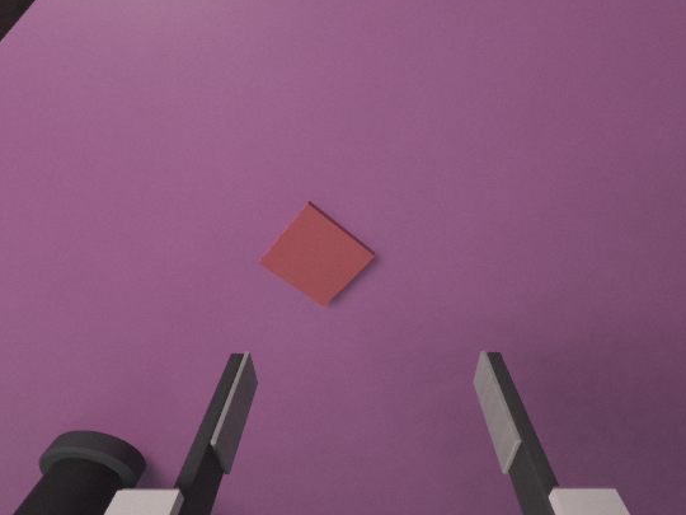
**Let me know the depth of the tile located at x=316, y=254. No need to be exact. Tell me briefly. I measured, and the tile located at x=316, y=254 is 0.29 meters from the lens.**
That's 0.29 meters.

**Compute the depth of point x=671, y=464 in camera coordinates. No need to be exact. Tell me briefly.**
The camera is 0.42 meters from point x=671, y=464.

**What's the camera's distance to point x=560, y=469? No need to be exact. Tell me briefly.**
0.44 meters from the camera.

